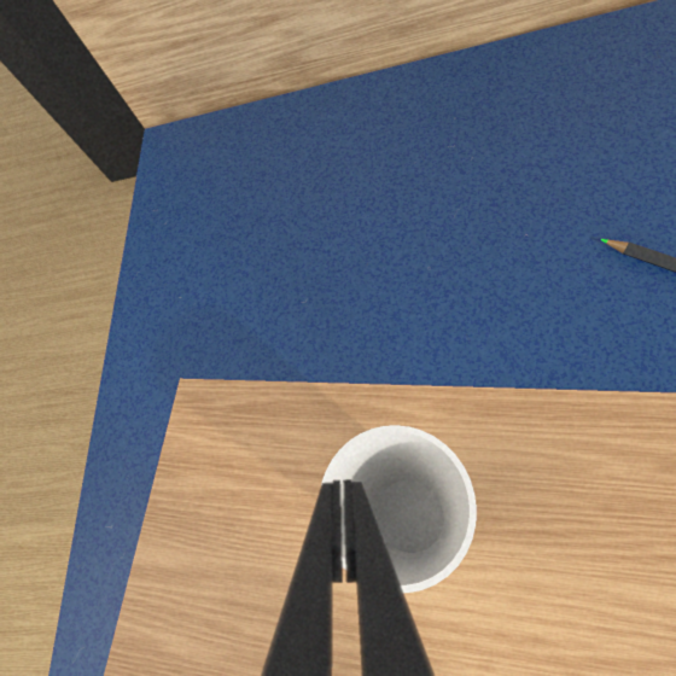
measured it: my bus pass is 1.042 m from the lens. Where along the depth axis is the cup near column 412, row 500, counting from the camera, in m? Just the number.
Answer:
0.313
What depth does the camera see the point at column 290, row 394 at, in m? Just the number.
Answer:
0.371
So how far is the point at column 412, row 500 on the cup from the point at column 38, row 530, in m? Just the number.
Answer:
1.179
